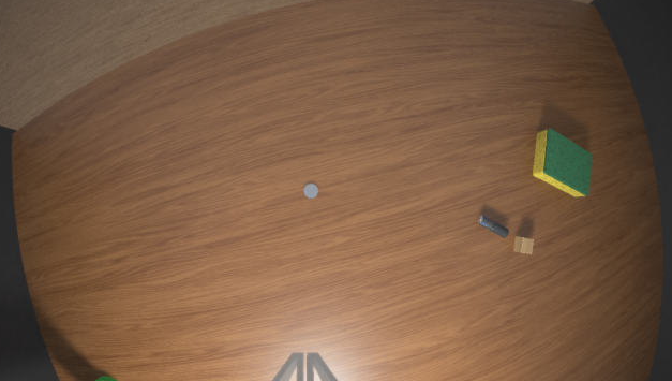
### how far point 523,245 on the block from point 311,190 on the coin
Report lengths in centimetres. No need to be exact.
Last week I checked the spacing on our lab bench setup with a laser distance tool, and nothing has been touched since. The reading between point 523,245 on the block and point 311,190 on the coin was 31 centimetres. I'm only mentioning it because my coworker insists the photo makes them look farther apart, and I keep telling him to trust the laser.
Taking depth into account, point 523,245 on the block and point 311,190 on the coin are 31 centimetres apart.

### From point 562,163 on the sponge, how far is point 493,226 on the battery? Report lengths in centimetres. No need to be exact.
A string stretched from point 562,163 on the sponge to point 493,226 on the battery would measure 16 centimetres.

